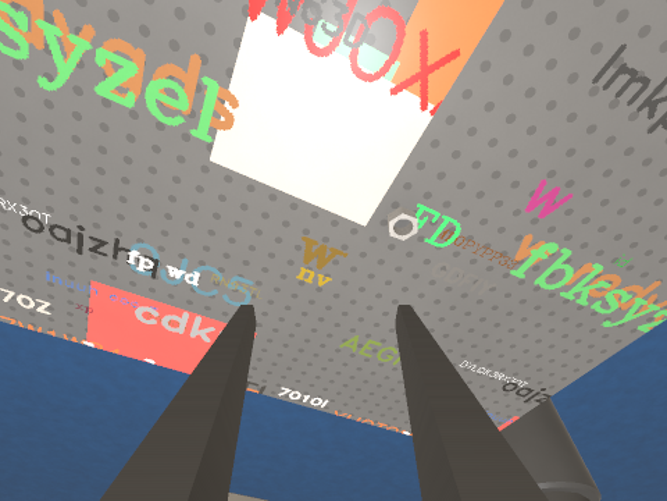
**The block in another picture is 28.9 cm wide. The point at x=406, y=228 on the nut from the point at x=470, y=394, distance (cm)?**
9.3 cm

